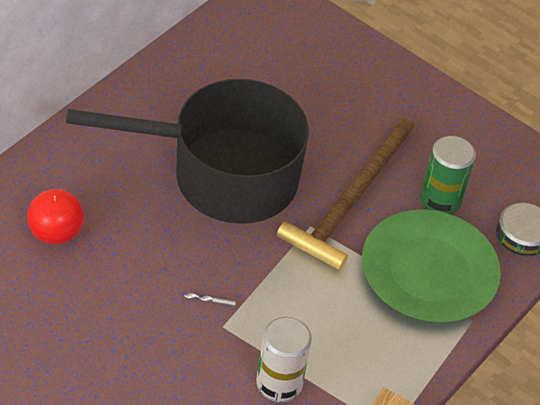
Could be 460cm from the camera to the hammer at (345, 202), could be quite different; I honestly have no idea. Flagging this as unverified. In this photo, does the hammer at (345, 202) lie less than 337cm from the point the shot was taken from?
Yes.
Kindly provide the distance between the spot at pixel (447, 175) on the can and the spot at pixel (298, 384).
42cm.
